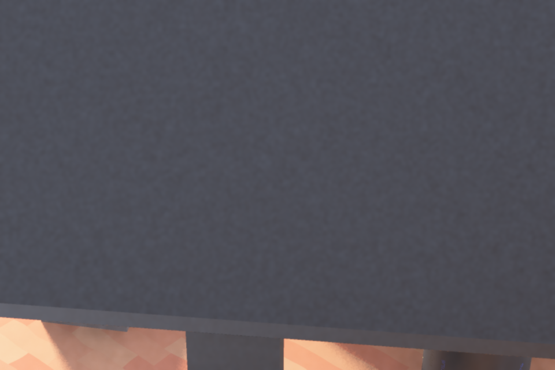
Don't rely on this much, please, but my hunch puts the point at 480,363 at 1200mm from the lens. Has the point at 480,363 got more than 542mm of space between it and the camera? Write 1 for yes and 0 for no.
1
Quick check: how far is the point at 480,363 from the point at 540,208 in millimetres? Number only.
200
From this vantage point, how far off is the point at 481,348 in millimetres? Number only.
630
